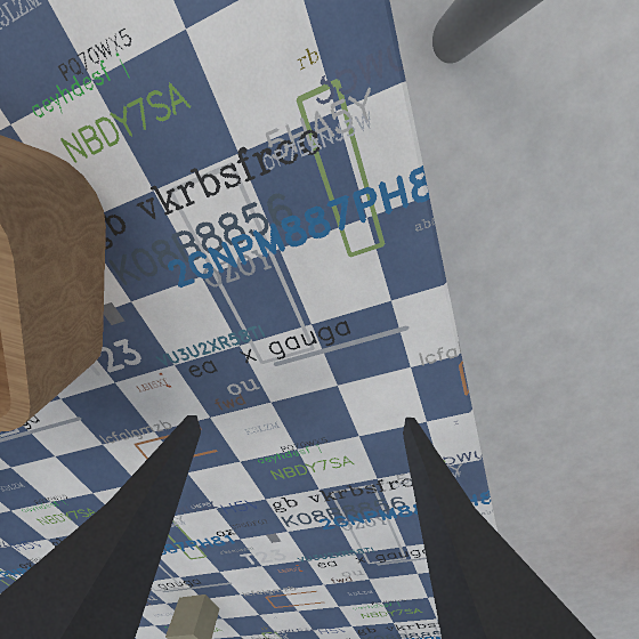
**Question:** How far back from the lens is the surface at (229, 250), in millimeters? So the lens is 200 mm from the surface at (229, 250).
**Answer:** 200 mm

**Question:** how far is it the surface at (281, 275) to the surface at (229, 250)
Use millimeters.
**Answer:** ~35 mm

